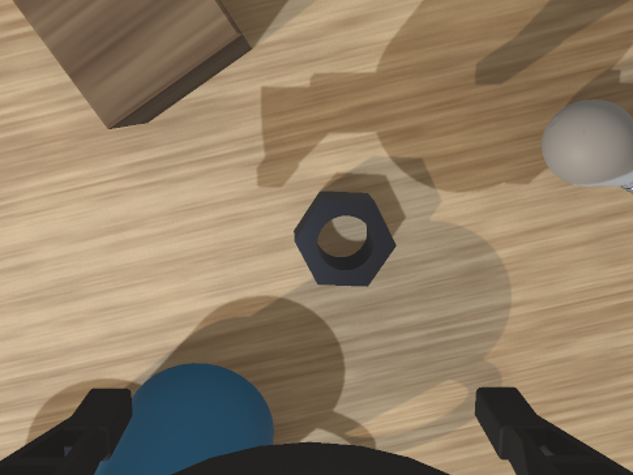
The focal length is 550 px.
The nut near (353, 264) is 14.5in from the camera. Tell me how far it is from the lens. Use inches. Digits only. 14.5
